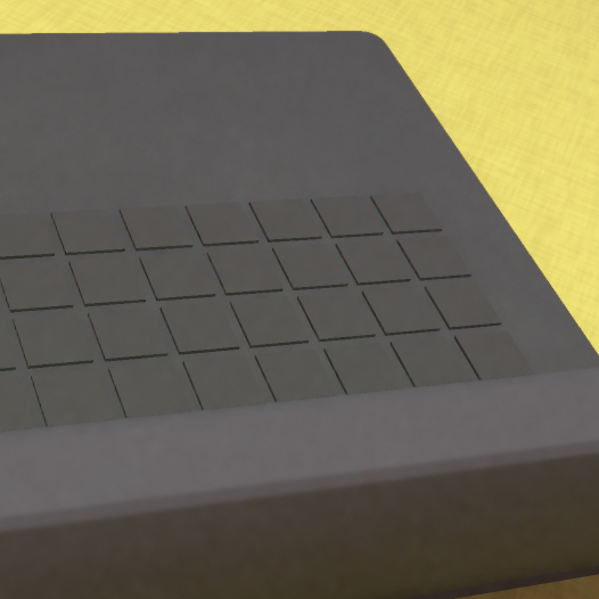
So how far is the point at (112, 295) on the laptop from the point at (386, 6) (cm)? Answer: Approx. 21.1 cm.
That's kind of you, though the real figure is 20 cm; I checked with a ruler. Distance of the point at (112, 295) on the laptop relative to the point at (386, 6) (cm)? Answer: 20 cm.
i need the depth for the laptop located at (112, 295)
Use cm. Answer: Approx. 36.7 cm.
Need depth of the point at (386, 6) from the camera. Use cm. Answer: Approx. 52.4 cm.
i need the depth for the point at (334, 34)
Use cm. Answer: Approx. 48 cm.
